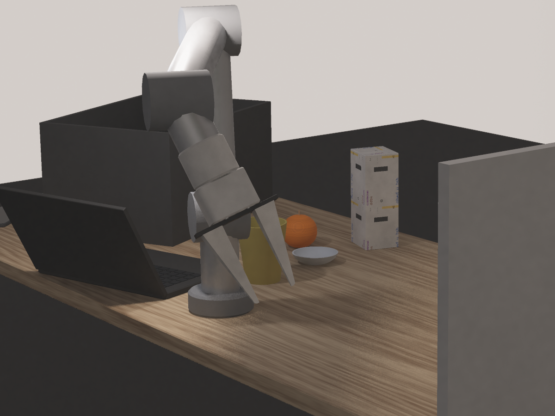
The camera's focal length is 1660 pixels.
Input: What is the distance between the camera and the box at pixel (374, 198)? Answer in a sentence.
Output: That's 10.2 feet.
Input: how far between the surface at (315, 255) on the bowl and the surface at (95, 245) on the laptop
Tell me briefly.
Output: Roughly 1.5 feet in a straight line.
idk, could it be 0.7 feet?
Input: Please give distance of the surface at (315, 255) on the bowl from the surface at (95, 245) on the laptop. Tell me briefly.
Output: Around 1.5 feet.
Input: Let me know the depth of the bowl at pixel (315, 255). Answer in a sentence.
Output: It's roughly 10 feet from the lens.
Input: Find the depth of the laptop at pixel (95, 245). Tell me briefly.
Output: Roughly 9.3 feet.
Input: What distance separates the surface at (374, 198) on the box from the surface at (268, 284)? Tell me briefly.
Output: Somewhere around 1.1 feet.
